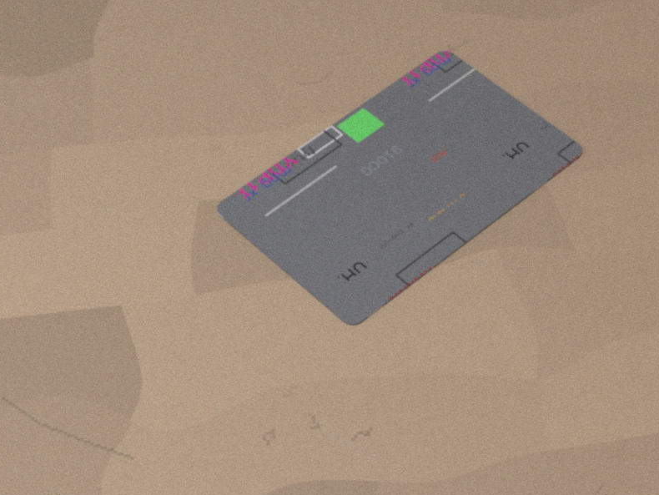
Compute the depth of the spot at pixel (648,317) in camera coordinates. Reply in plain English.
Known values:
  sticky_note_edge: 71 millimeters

About 447 millimeters from the camera.

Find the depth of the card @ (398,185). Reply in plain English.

Somewhere near 475 millimeters.

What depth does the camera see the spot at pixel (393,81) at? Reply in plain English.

That's 500 millimeters.

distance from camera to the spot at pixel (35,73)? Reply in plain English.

Looks like 505 millimeters.

